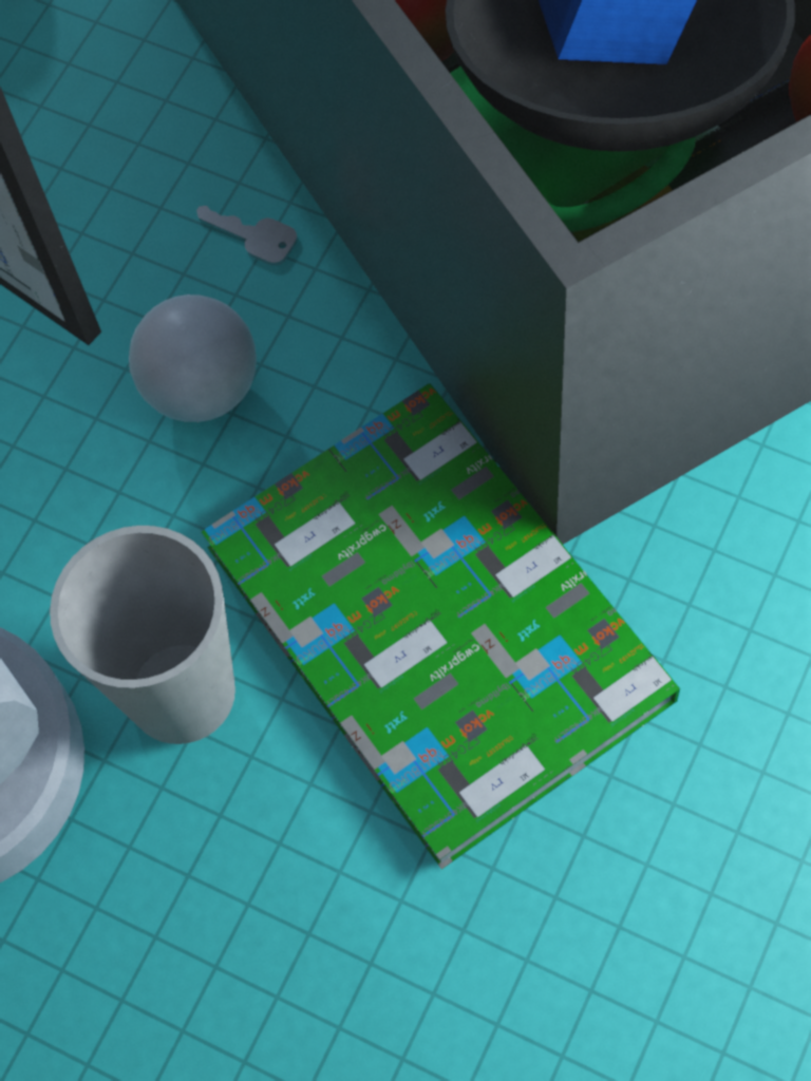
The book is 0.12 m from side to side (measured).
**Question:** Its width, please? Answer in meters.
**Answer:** 0.12 m.

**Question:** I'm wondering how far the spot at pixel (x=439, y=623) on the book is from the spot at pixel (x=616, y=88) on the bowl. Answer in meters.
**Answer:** Approx. 0.22 m.

